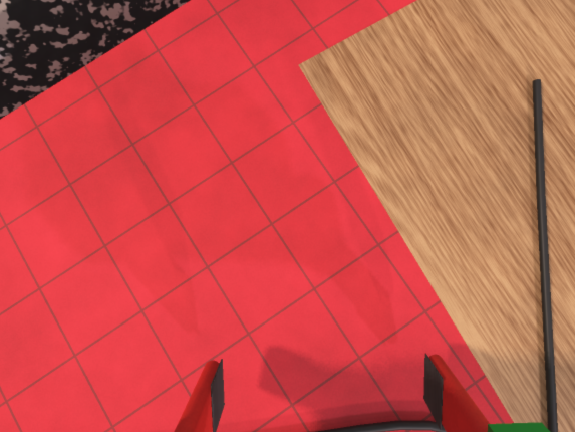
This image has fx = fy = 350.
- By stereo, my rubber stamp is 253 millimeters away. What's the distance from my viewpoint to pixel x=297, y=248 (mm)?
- 198 millimeters
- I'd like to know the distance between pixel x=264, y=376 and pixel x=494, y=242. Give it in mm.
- 144 millimeters
